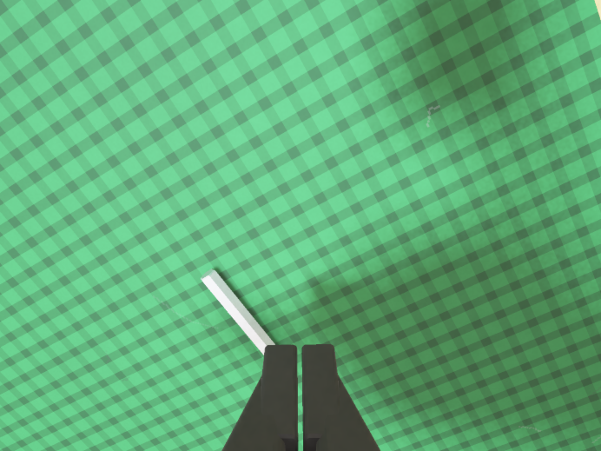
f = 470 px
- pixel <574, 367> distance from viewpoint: 16.1cm.
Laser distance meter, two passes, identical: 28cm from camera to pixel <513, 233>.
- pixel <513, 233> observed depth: 28cm.
